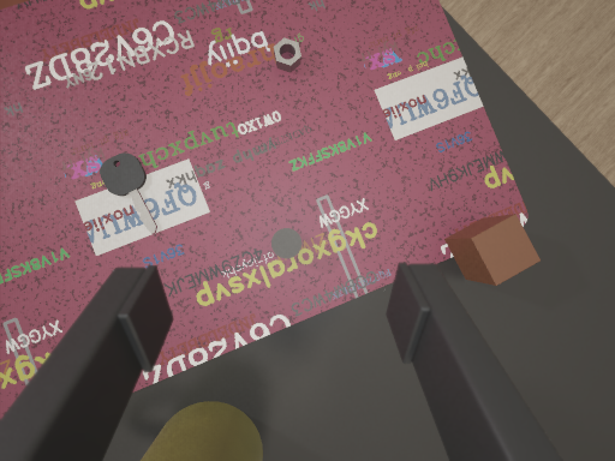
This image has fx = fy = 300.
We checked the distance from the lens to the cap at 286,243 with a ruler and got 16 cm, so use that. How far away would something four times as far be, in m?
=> 0.64m
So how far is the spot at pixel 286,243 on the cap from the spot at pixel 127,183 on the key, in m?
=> Approx. 0.096m
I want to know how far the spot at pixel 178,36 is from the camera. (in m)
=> Approx. 0.176m
